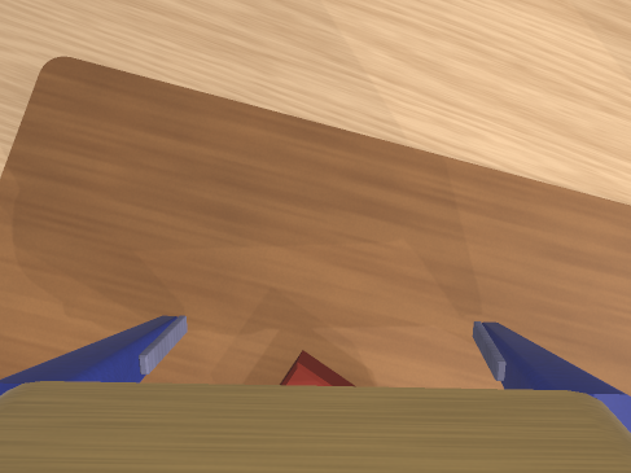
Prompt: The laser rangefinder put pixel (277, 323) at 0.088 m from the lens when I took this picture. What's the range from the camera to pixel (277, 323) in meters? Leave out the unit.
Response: 0.088

